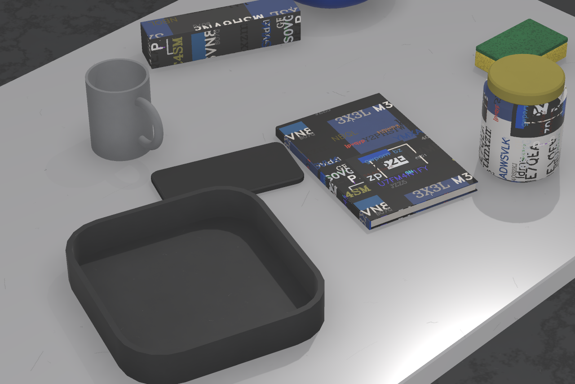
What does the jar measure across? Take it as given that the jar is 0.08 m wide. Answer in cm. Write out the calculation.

Actual size = 8.0 cm (given)
No estimate is needed, so the answer is 8.0 cm.
